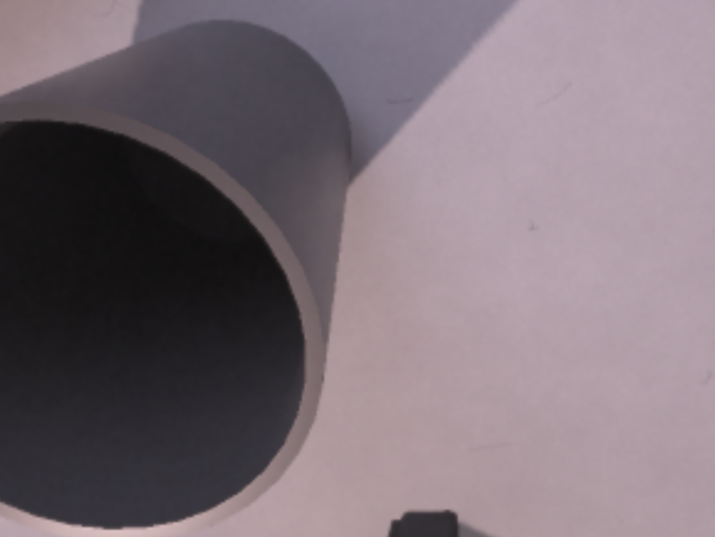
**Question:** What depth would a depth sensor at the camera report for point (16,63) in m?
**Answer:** 0.289 metres

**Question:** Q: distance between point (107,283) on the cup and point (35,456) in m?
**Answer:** 0.051 metres

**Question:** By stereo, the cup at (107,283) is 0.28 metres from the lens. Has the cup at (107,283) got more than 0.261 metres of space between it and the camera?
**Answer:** Yes

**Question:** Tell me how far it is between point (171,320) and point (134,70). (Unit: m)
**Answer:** 0.078 metres

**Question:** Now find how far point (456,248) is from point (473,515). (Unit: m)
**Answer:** 0.085 metres

